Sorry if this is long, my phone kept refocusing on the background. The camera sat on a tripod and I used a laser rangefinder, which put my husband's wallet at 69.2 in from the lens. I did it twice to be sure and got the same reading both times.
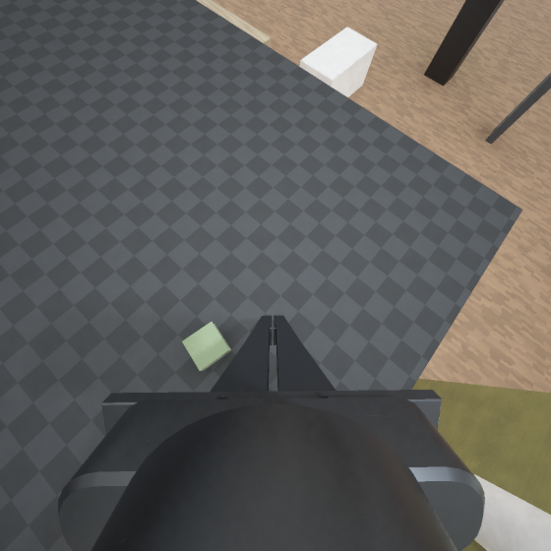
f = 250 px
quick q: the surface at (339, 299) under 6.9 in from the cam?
No

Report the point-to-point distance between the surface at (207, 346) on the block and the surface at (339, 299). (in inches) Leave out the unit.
5.1

